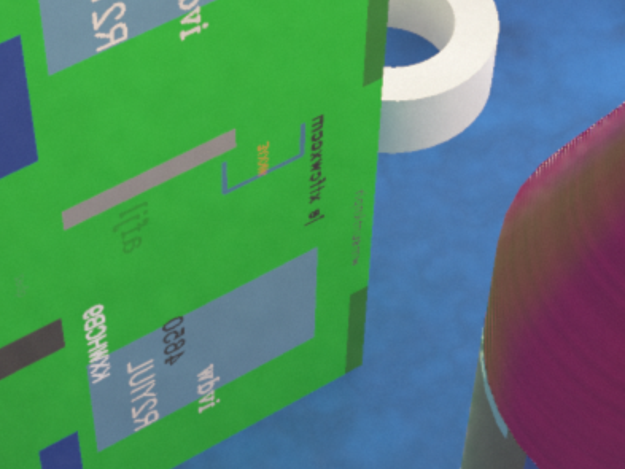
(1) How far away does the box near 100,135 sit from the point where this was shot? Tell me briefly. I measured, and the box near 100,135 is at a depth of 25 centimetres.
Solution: That's 25 centimetres.
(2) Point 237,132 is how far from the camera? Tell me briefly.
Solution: The camera is 27 centimetres from point 237,132.
